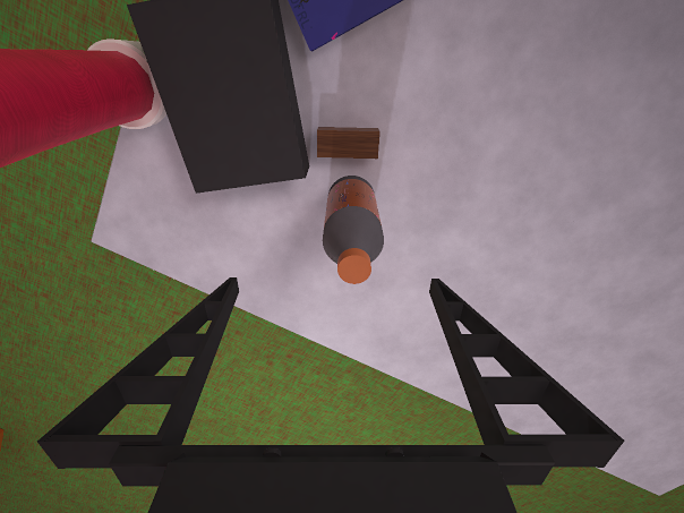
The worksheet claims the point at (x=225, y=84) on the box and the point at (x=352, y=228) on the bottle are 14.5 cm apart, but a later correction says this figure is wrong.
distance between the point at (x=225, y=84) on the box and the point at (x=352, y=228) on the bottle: 19.6 cm.
